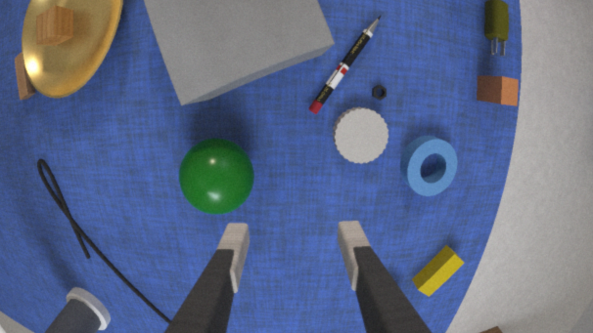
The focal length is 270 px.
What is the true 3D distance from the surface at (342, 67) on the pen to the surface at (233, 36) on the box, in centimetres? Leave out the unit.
10.7
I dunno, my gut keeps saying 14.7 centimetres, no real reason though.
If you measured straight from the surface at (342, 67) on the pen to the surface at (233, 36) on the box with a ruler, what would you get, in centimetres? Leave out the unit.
10.7
